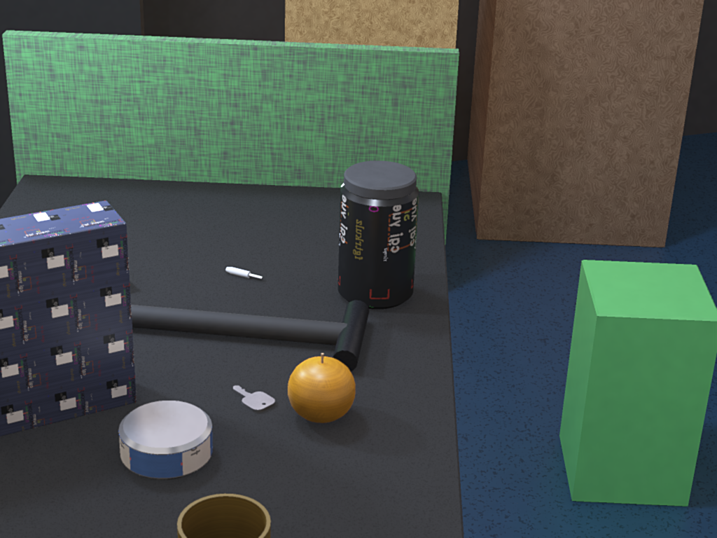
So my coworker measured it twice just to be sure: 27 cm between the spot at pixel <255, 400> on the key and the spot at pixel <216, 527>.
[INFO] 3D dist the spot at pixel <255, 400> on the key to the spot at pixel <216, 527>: 27 cm
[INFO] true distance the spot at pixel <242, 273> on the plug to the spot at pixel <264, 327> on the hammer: 15.5 cm
